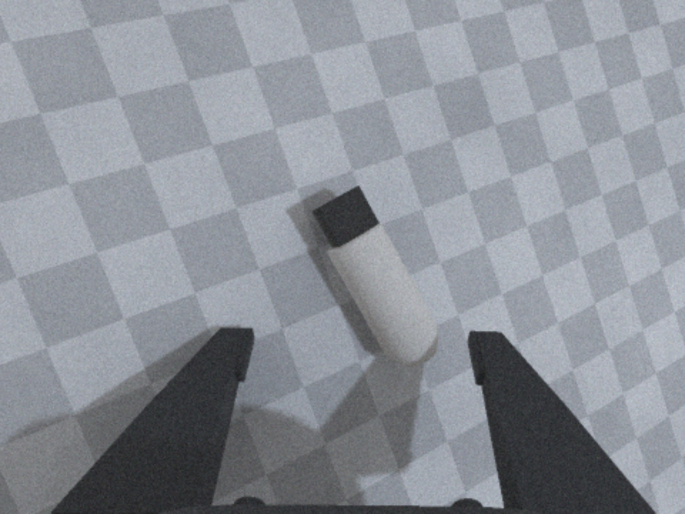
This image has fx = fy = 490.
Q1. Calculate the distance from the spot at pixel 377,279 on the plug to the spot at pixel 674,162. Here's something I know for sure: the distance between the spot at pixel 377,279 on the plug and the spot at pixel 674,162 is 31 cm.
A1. 31 cm

